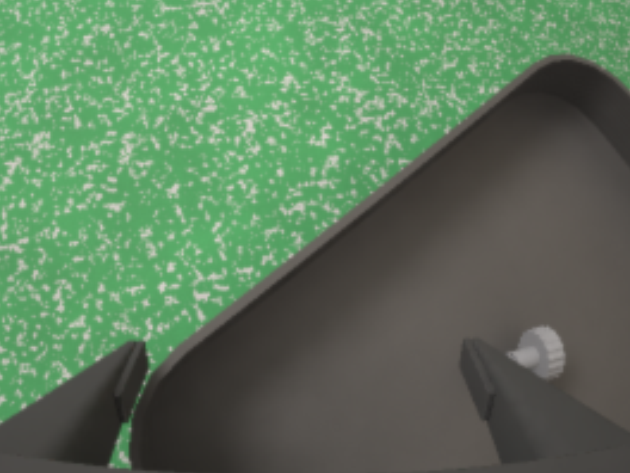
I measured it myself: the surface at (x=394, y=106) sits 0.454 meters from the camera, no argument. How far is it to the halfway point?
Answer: 0.227 meters
